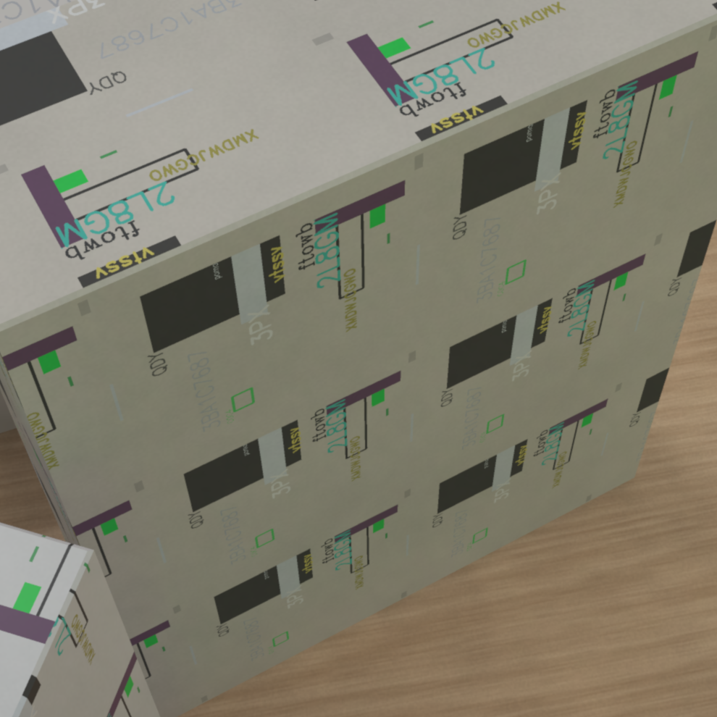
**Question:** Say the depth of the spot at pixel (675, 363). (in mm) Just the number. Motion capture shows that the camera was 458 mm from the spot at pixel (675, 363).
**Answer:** 458

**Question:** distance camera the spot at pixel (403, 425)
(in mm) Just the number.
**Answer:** 329

